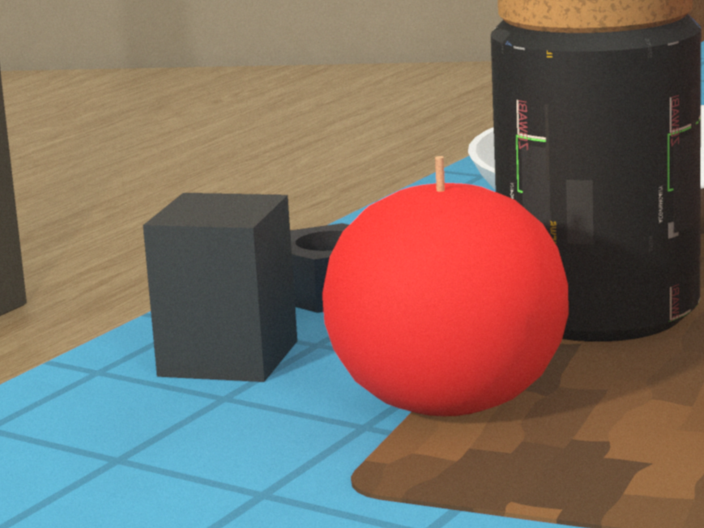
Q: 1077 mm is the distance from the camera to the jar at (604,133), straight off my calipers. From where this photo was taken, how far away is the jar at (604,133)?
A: It's 1077 mm away.
